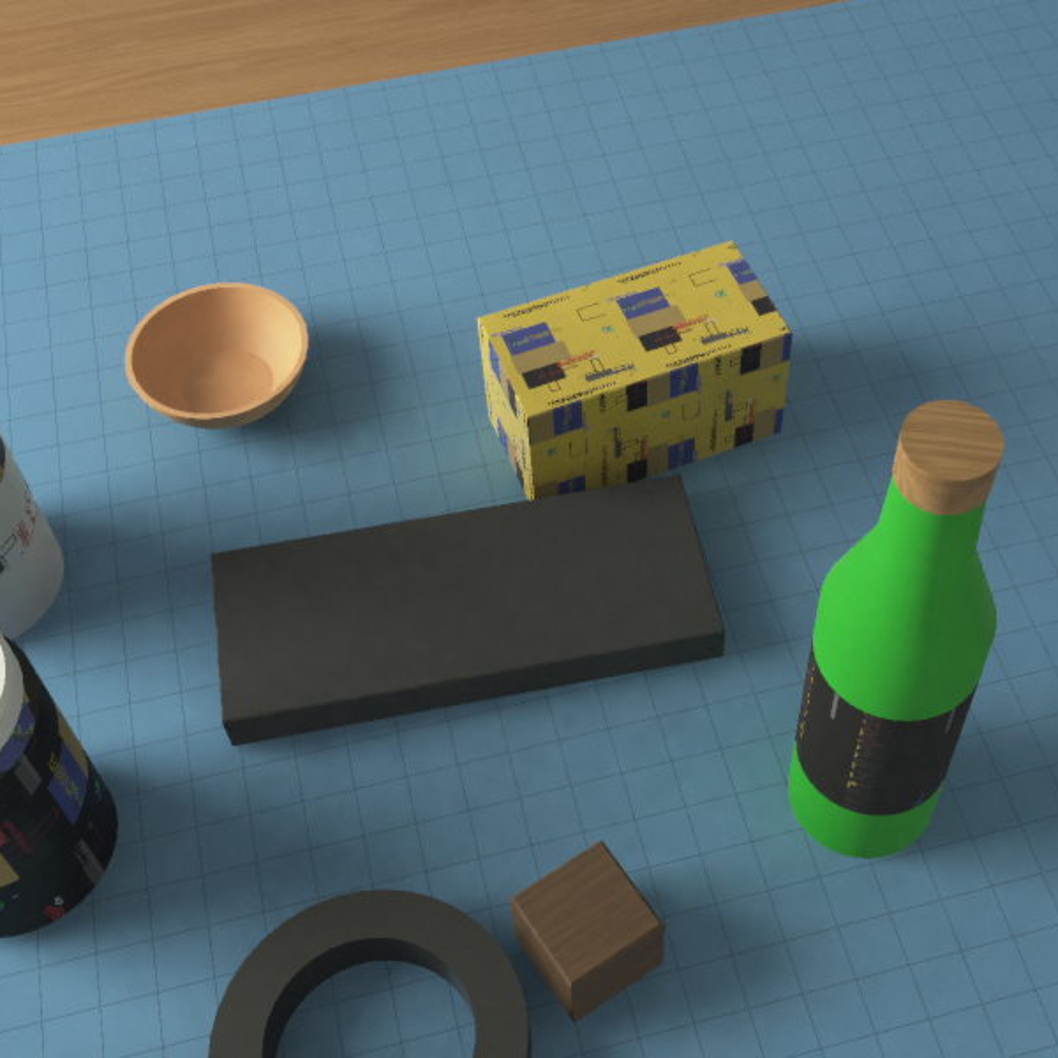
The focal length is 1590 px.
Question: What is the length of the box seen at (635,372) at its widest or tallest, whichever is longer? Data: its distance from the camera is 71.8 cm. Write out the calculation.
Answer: Depth ≈ 71.8 cm (your figure)
Opposite edges: (491, 419), (788, 328)
Span in pixels = √((788 − 491)² + (419 − 328)²) = 311 px
Actual span = depth × span in pixels / focal length = 71.8 × 311 / 1590 = 14.0 cm
